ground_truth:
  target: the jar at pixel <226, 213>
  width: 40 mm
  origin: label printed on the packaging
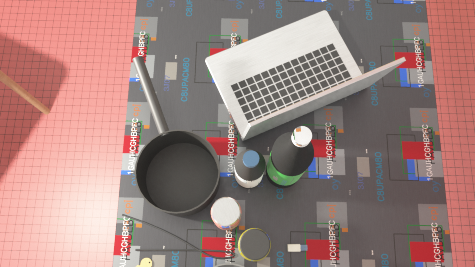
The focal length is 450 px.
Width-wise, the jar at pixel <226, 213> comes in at 40 mm.
